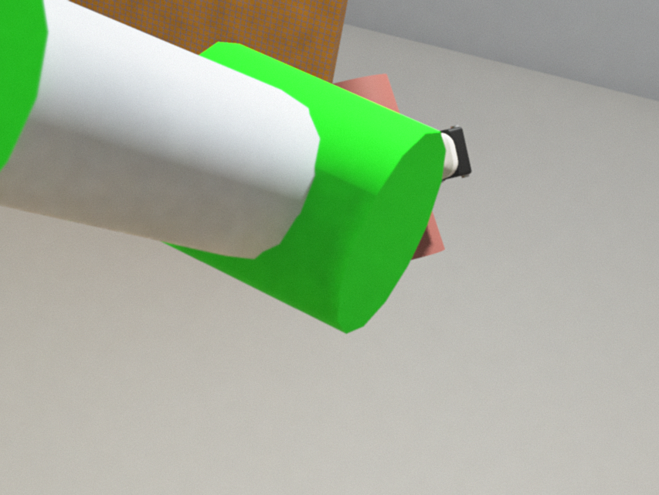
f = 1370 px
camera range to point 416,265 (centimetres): 251
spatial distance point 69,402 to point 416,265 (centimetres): 72
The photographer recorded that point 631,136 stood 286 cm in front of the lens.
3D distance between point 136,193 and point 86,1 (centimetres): 197
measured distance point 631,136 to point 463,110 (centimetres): 36
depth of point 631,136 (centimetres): 286
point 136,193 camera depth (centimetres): 40
